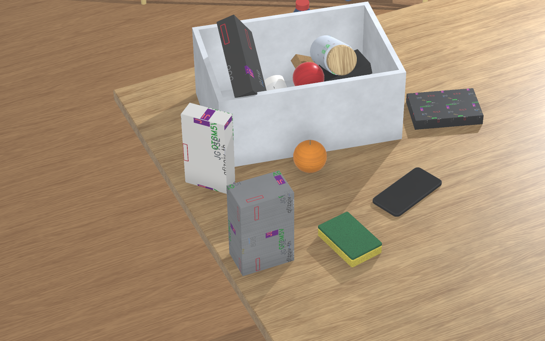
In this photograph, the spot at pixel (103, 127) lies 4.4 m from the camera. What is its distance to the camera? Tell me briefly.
The camera is 4.4 m from the spot at pixel (103, 127).

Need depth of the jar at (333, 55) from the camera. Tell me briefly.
It's 3.1 m away.

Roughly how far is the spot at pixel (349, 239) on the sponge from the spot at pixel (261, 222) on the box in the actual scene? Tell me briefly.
Straight line: 0.23 m.

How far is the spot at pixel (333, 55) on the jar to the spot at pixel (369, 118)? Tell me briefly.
I get 0.18 m.

